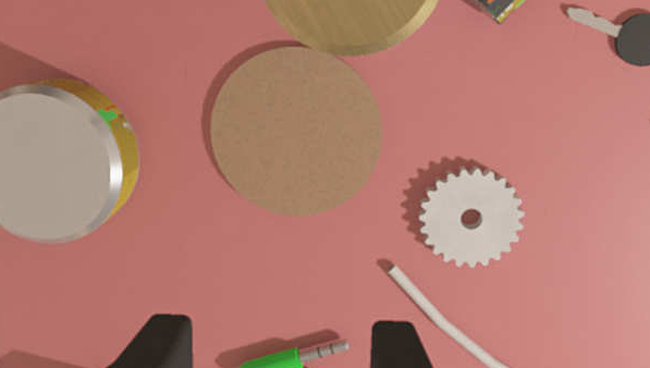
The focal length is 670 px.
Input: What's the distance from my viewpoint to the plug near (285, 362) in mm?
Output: 387 millimeters
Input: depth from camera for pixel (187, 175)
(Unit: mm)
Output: 373 millimeters
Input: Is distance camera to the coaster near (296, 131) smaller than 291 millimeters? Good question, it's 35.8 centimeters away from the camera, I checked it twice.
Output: no
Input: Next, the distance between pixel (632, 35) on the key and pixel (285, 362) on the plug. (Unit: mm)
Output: 255 millimeters
